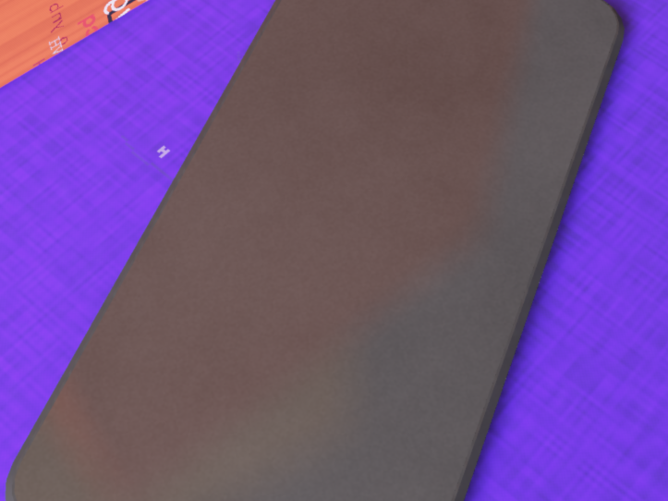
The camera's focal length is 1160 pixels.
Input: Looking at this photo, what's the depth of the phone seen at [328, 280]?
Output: 22.2cm
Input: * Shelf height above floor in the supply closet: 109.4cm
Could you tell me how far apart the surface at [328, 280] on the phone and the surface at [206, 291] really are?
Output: 2.3cm
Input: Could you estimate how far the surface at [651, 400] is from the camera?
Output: 21.8cm
